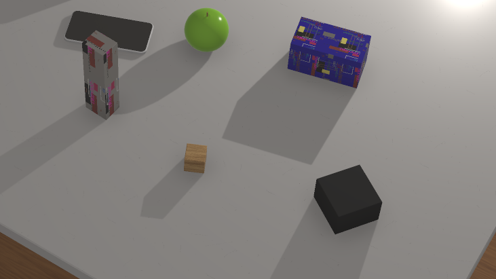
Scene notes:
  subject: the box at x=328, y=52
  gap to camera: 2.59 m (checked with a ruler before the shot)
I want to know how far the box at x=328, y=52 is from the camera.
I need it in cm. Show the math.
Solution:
Distance from the camera = 259.0 cm (as stated)
So the depth is 259.0 cm.
